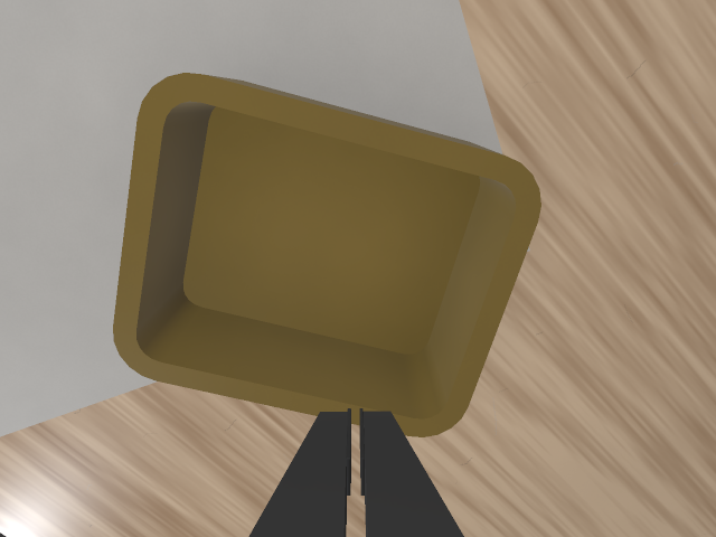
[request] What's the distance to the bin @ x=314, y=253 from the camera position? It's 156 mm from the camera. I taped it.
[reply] It's 156 mm away.
